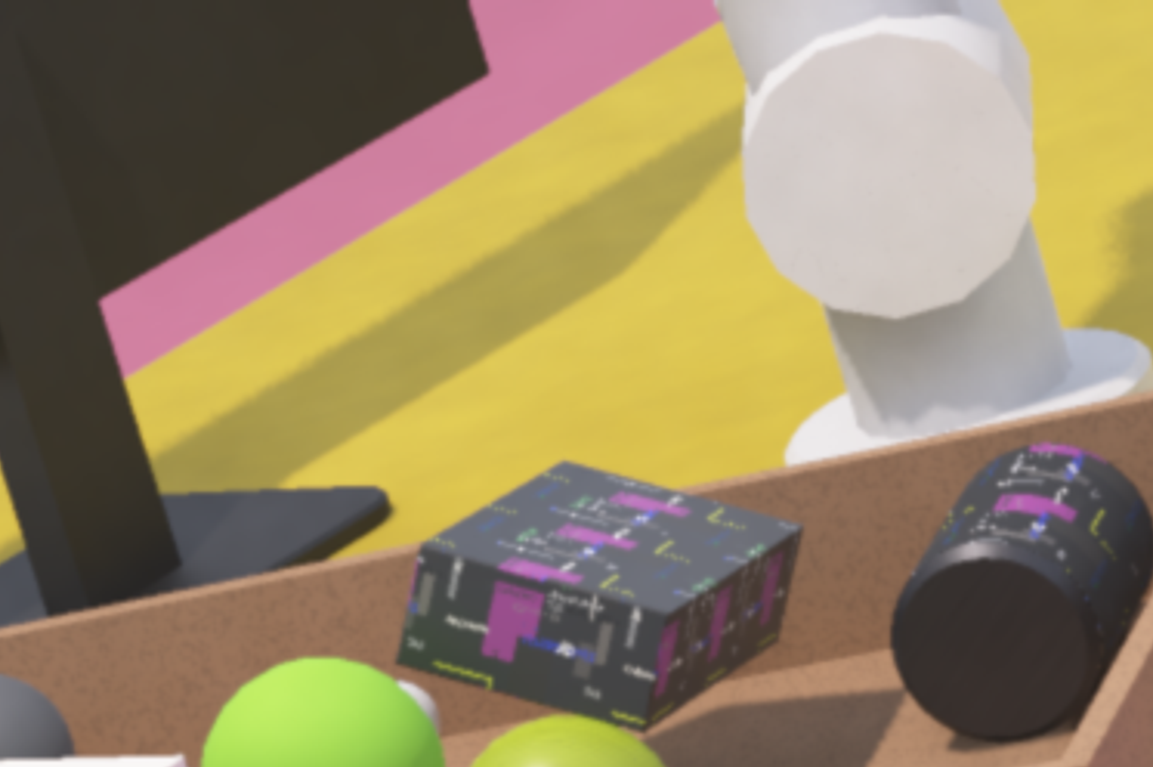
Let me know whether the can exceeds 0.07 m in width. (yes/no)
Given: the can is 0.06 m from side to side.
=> No
